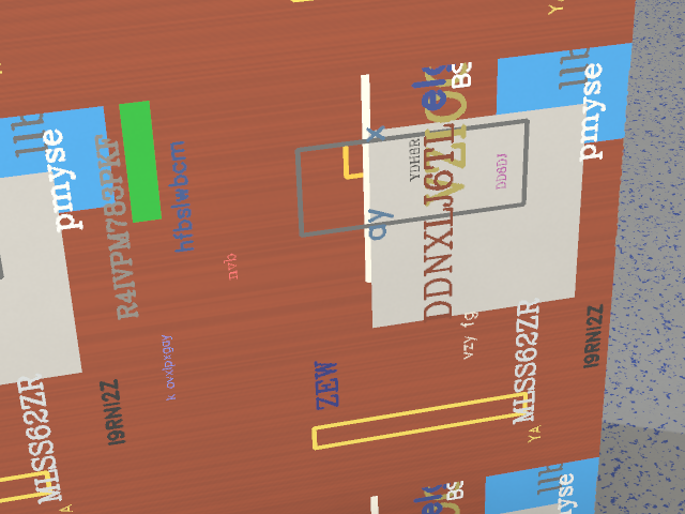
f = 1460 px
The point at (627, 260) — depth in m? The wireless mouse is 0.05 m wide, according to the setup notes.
approx. 0.44 m
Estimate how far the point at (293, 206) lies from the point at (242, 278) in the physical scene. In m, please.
approx. 0.018 m
